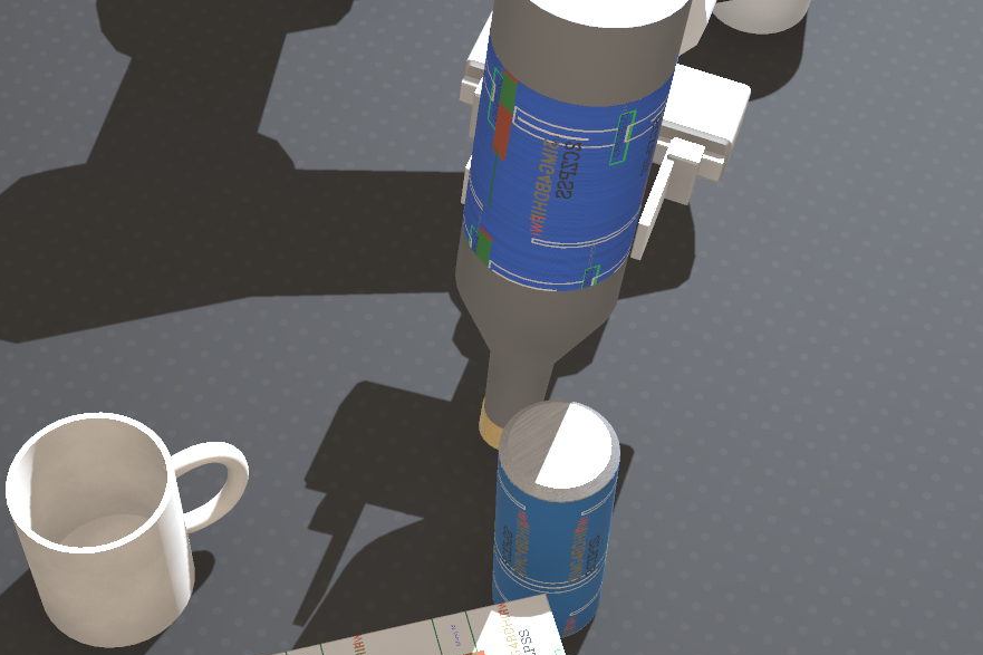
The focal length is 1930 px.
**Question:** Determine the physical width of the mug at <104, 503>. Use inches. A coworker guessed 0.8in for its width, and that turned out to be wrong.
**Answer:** ~3.9in

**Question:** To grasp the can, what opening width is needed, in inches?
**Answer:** ~2in

